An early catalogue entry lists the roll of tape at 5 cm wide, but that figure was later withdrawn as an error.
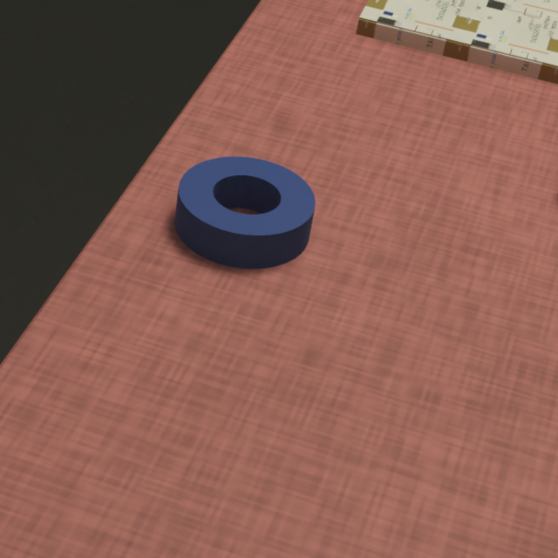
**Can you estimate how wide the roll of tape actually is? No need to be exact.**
6 cm

